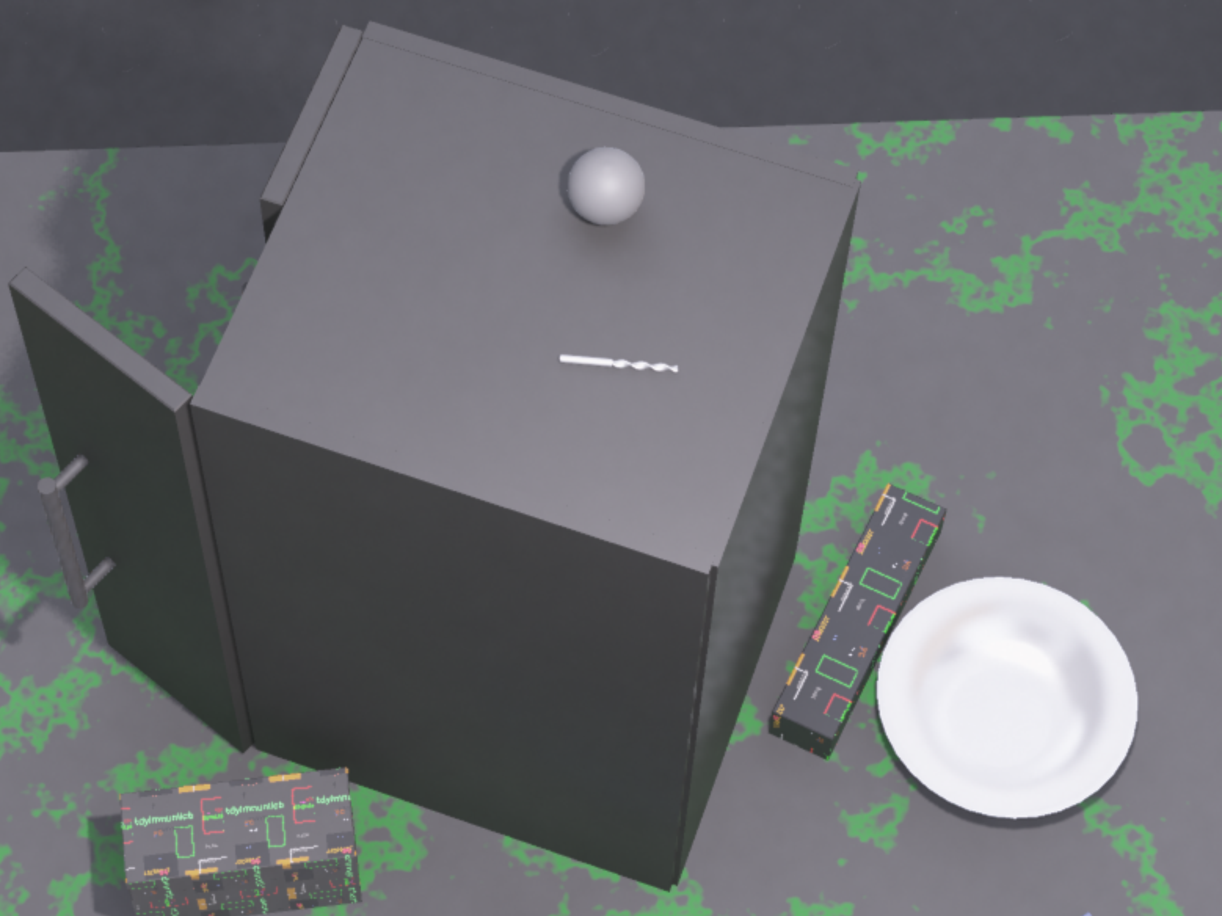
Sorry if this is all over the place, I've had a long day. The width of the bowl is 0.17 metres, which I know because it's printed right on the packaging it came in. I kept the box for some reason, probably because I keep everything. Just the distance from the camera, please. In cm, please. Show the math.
Real span ≈ 17.0 cm (from the question)
Edge pixels: (879, 697), (1136, 697)
Span in the image = 1136 - 879 = 257 px
Focal length ≈ 3230 px
Depth = focal length · real span / span in the image = 3230 · 17.0 / 257 = 213.7 cm
